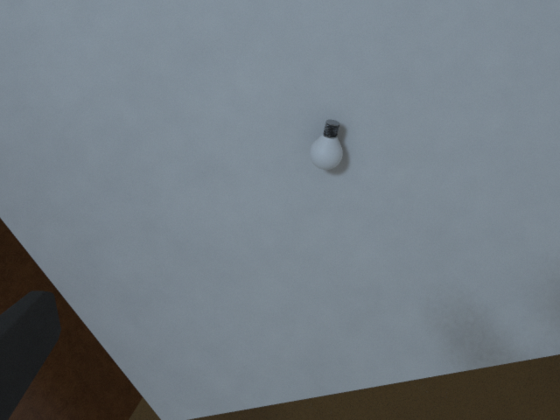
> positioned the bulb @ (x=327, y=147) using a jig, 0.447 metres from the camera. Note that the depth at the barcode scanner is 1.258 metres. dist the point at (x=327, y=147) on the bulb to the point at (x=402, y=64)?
0.096 metres
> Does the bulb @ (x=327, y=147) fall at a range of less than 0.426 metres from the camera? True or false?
false
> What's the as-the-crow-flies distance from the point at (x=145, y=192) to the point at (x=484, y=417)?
1.406 metres
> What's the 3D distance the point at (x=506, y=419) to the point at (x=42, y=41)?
1.593 metres
